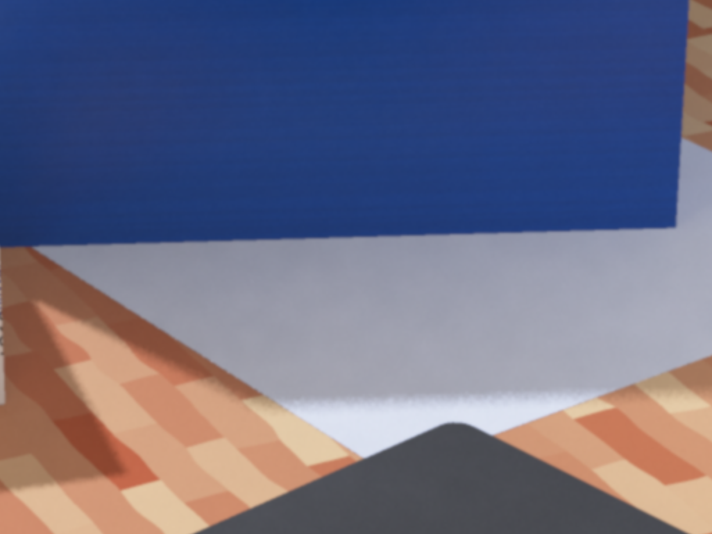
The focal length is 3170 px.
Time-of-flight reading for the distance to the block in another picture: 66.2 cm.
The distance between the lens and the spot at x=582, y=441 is 112.3 cm.
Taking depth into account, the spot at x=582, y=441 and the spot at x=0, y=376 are 20.9 cm apart.
